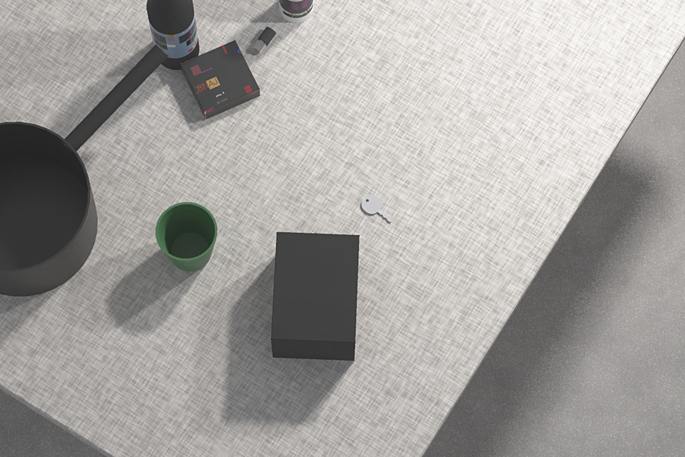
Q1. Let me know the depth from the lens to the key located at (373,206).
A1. 2.64 m

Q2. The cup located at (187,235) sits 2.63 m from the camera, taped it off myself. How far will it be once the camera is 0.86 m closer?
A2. 1.77 m

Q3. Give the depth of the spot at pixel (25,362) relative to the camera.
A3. 2.58 m

